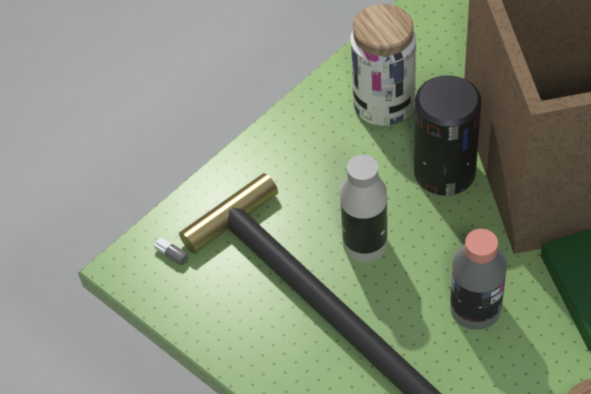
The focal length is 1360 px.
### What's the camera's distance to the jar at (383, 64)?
1.4 m.

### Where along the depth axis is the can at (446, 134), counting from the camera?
1.35 m.

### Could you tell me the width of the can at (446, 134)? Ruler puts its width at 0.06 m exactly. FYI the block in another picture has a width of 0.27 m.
0.06 m.

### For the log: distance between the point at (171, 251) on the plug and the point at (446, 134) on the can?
0.28 m.

